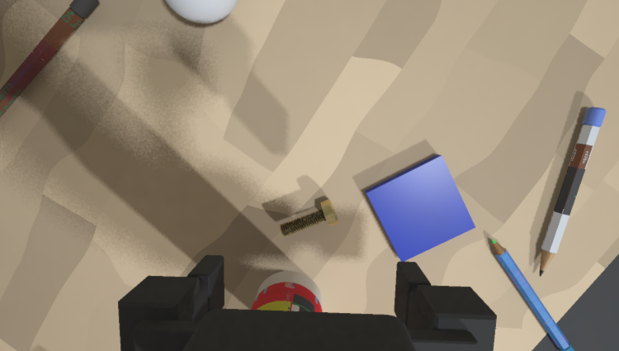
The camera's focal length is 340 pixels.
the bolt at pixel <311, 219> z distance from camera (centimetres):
19.7
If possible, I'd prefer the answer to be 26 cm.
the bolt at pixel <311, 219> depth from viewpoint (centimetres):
19.7
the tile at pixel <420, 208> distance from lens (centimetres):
19.7
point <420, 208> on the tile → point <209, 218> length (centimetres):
12.7
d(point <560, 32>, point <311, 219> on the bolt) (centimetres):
17.3
